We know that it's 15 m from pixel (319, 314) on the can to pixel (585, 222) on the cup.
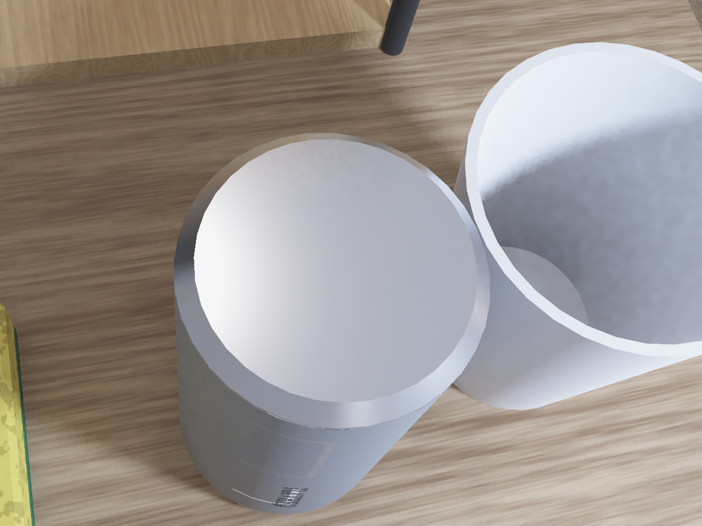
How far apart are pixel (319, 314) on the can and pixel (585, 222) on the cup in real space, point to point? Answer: I think there's been a mix-up: it looks like 15.3 cm, not 15 m.
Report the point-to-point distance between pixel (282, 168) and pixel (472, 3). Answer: 21.3 cm.
